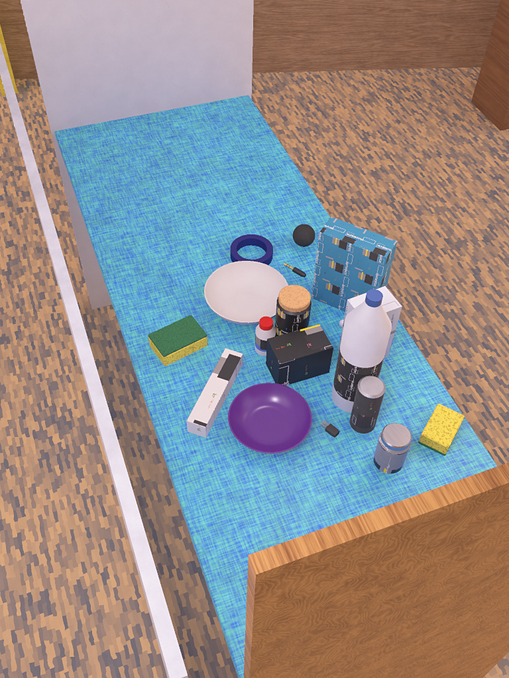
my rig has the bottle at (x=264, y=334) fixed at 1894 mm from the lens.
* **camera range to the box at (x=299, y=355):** 1822 mm
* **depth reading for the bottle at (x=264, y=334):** 1894 mm
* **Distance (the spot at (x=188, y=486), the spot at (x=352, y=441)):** 428 mm
